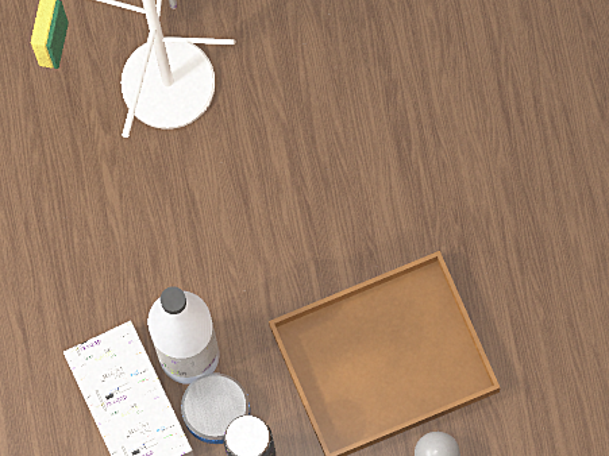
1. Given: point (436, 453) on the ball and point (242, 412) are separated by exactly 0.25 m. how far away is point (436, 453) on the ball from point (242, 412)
0.25 m.
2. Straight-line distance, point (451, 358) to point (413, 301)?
0.09 m.
